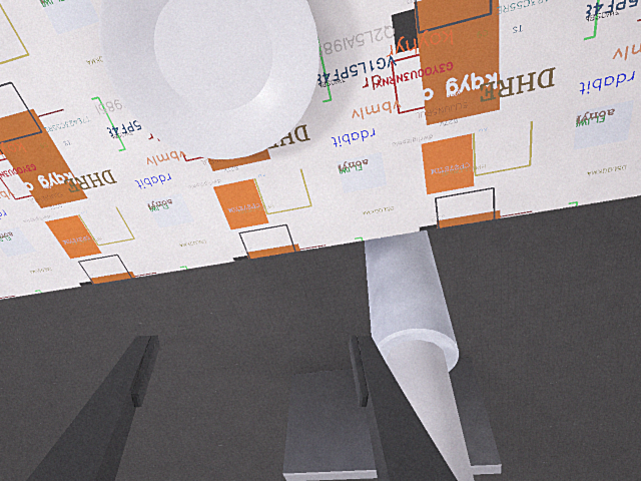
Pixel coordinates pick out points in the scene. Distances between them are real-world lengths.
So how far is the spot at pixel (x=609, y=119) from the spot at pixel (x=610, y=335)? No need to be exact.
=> 142 centimeters.
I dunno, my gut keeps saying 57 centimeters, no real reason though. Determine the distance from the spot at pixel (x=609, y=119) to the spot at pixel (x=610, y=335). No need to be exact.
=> 142 centimeters.
